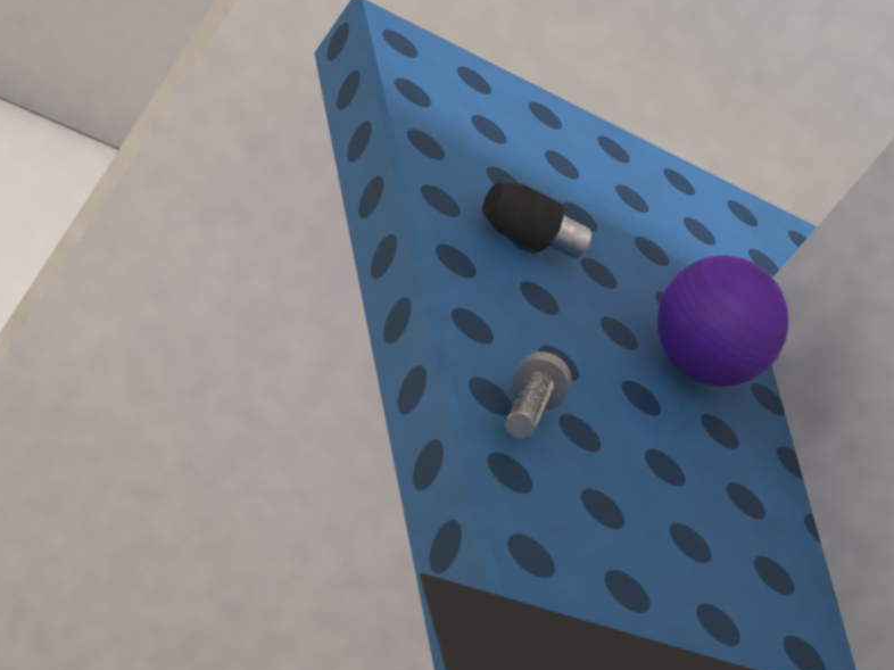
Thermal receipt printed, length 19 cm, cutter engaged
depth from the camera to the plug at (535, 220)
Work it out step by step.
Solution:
True size ≈ 3.6 cm
Edges: (486, 195), (588, 246)
Size in the image = √((588 - 486)² + (246 - 195)²) = 114 px
Focal length ≈ 2090 px
Distance = focal length · true size / size in the image = 2090 · 3.6 / 114 = 66.0 cm
